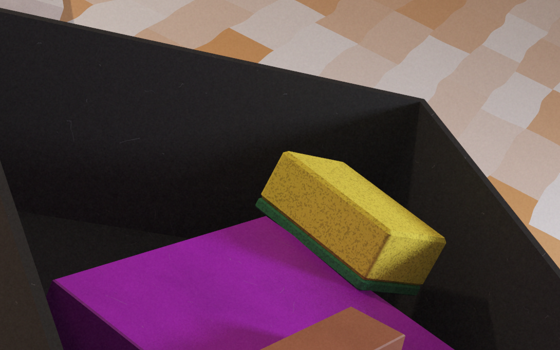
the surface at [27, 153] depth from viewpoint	0.901 m.
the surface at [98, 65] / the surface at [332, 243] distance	0.163 m.
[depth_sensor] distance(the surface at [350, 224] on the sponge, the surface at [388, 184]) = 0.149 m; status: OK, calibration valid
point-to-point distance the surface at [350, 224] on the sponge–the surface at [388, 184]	0.149 m.
